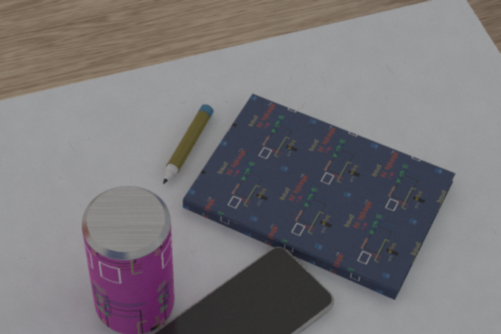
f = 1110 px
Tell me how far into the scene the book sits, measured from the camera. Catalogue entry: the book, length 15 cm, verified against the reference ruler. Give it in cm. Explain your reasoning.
True span = 15.0 cm (your figure)
Edges: (217, 146), (425, 236)
Span in pixels = sqrt((425 - 217)^2 + (236 - 146)^2) = 227 px
Distance = focal length * true span / span in pixels = 1110 * 15.0 / 227 = 73.3 cm
